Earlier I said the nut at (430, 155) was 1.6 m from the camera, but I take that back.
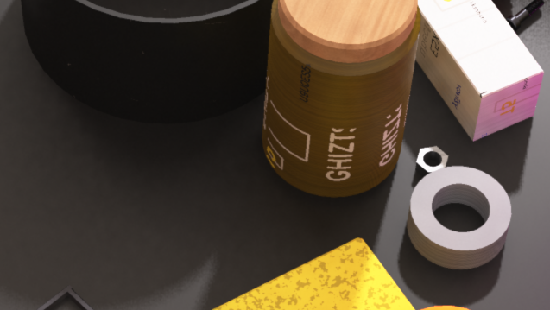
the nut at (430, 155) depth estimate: 1.33 m
